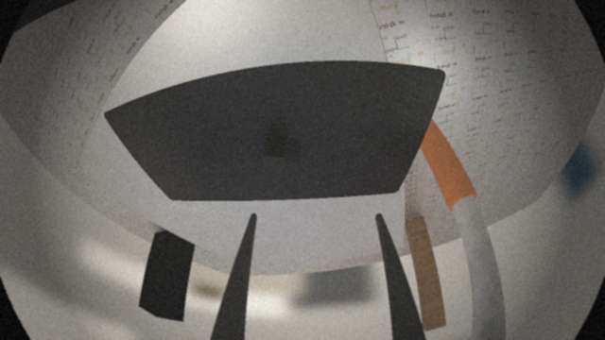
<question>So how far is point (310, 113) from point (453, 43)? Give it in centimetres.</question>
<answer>approximately 104.7 centimeters</answer>
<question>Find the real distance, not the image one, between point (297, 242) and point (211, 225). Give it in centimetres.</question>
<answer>approximately 25.4 centimeters</answer>
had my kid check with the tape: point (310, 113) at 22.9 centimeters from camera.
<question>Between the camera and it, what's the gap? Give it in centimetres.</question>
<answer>22.9 centimeters</answer>
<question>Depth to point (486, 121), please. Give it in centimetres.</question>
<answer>approximately 100.5 centimeters</answer>
